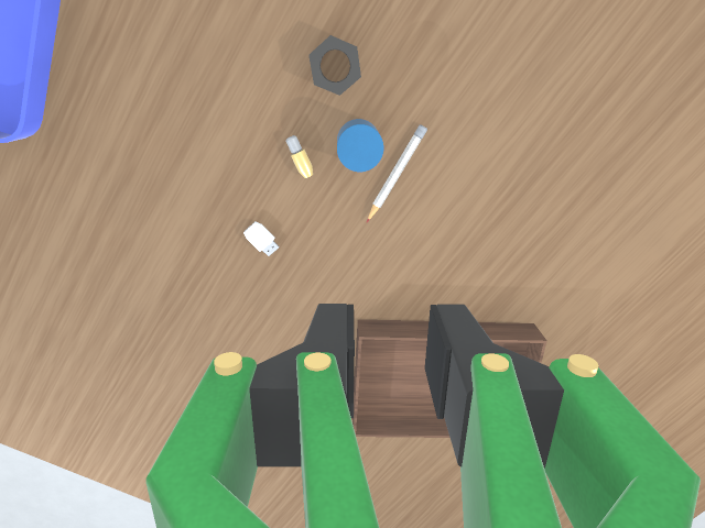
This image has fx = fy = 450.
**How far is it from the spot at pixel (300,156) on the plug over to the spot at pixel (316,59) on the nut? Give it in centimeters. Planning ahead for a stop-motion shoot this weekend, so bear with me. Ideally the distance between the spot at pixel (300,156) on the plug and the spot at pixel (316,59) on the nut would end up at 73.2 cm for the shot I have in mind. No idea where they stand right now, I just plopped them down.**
Approx. 7.9 cm.

